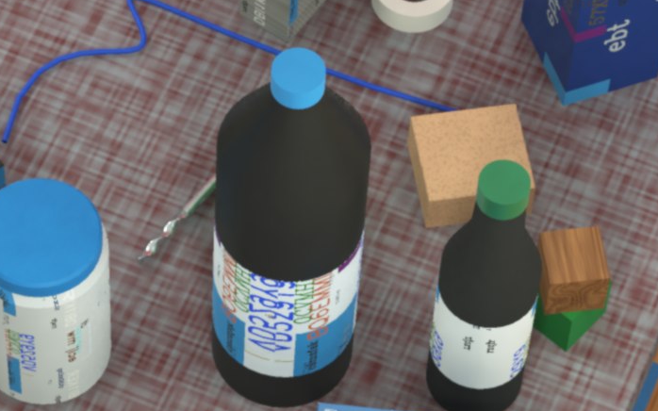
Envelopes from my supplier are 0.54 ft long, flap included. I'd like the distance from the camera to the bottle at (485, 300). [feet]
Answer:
6.8 ft.
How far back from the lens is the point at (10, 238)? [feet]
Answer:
6.9 ft.
